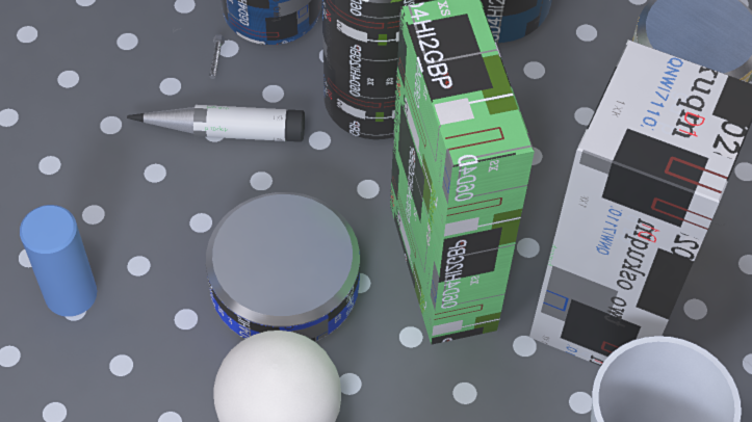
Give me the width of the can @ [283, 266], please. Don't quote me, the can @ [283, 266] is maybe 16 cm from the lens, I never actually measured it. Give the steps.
Distance ≈ 79.8 cm
Edge pixels: (206, 267), (359, 267)
Size in the image = 359 − 206 = 153 px
Focal length ≈ 1460 px
True size = distance × size in the image ÷ focal length = 79.8 × 153 ÷ 1460 = 8.4 cm
